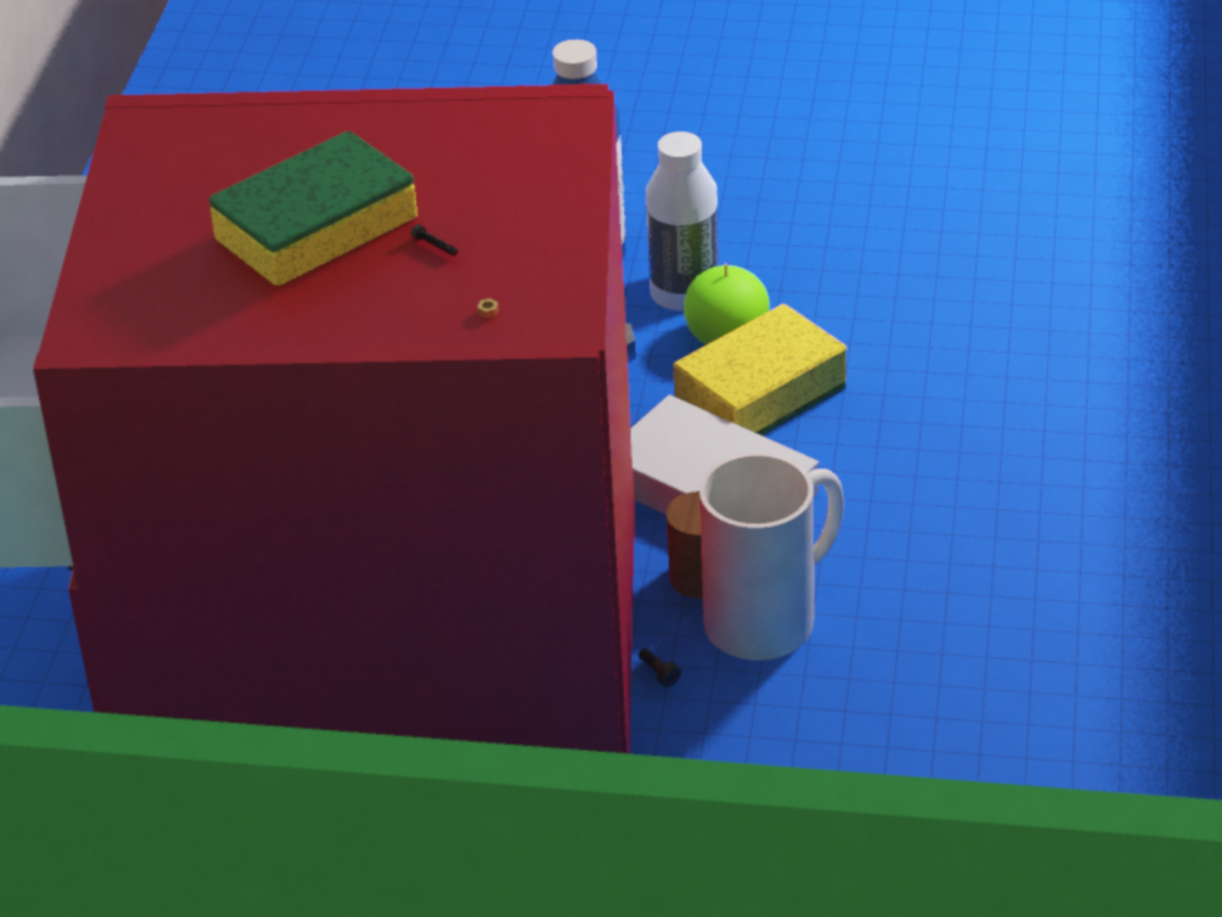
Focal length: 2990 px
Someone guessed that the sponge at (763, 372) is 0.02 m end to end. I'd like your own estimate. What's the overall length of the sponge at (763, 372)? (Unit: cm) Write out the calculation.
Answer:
Depth ≈ 204.0 cm
Opposite edges: (702, 408), (832, 337)
Size in the image = √((832 - 702)² + (408 - 337)²) = 148 px
Physical size = depth × size in the image / focal length = 204.0 × 148 / 2990 = 10.1 cm
